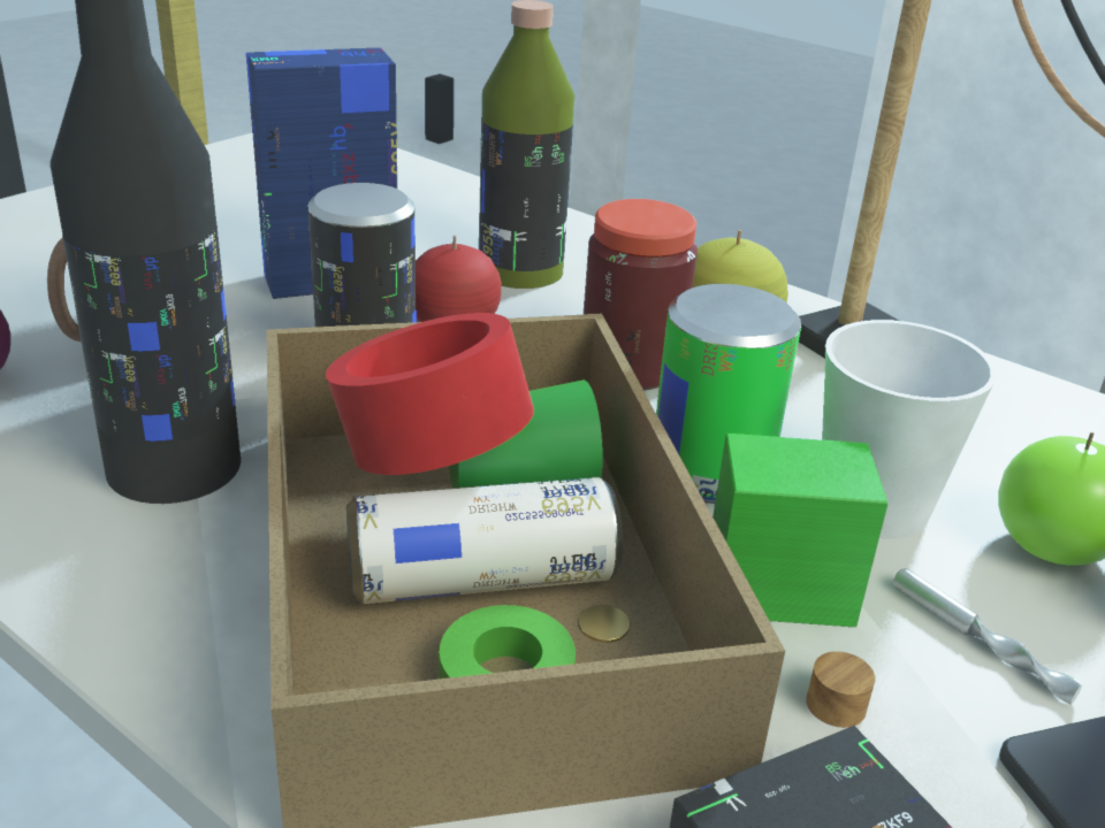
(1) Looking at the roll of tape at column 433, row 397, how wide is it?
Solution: approximately 0.093m
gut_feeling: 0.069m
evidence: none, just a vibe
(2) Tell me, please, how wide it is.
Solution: approximately 0.093m
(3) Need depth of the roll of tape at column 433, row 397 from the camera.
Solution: approximately 0.549m
